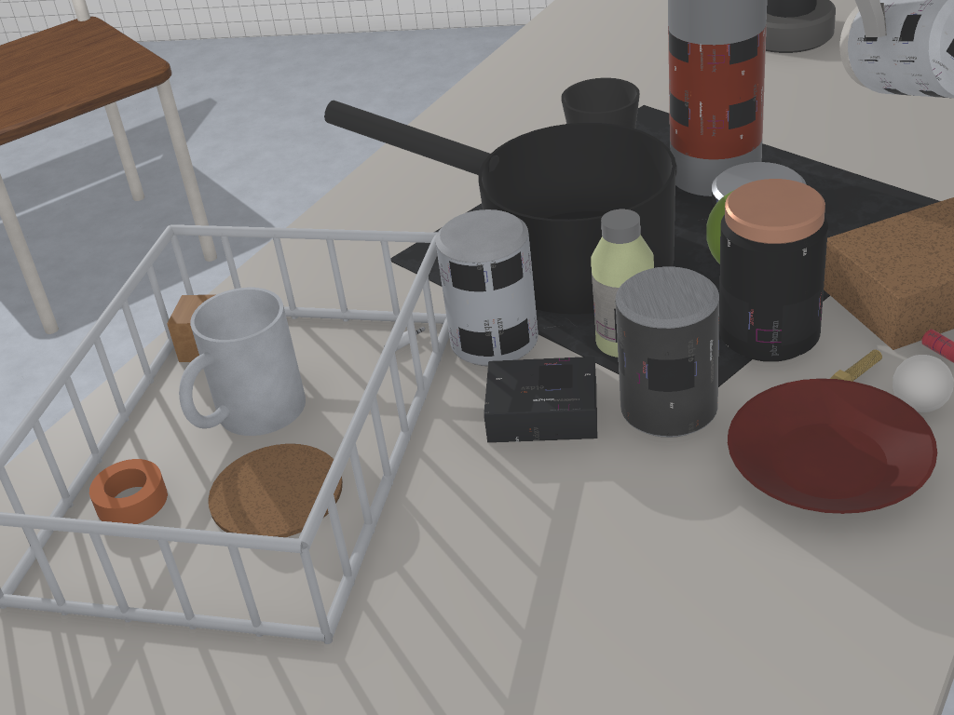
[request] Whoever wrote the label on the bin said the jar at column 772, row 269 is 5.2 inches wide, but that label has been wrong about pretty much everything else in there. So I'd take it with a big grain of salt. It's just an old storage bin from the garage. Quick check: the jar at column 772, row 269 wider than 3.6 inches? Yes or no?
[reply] no
